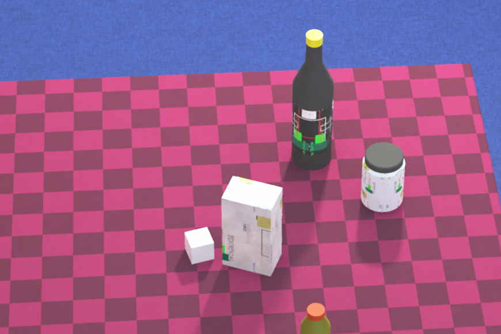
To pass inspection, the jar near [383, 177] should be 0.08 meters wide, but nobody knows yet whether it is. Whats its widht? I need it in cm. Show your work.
Depth ≈ 371.9 cm
Edge pixels: (361, 176), (403, 178)
Size in pixels = √((403 − 361)² + (178 − 176)²) = 42 px
Focal length ≈ 2030 px
Real size = depth × size in pixels / focal length = 371.9 × 42 / 2030 = 7.7 cm
